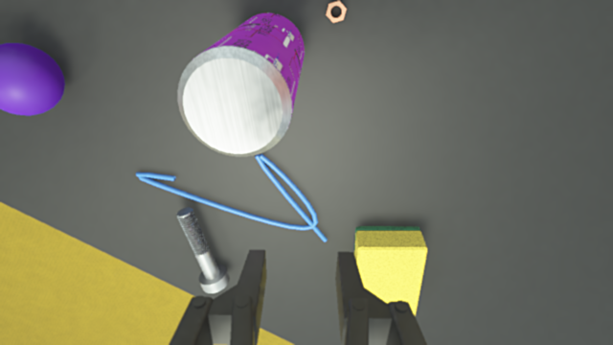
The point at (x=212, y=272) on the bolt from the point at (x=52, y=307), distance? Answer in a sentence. The straight-line distance between the point at (x=212, y=272) on the bolt and the point at (x=52, y=307) is 80.7 in.
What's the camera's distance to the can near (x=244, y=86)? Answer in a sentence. The can near (x=244, y=86) has a depth from the camera of 6.1 in.
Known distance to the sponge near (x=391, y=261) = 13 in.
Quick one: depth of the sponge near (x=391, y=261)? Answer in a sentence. The distance between the lens and the sponge near (x=391, y=261) is 13 in.
